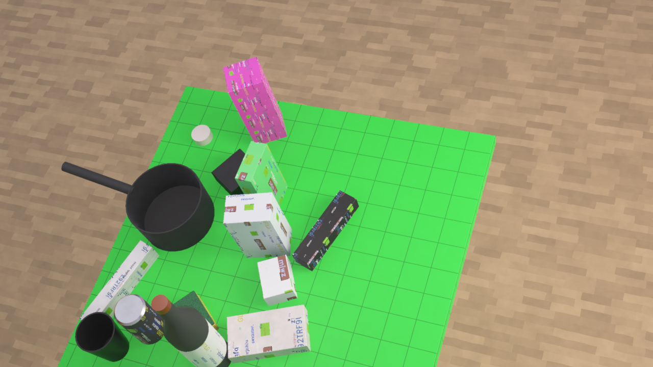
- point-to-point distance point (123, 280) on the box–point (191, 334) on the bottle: 0.33 m
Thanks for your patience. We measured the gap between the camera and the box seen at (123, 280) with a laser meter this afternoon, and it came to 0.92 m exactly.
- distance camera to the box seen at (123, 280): 0.92 m
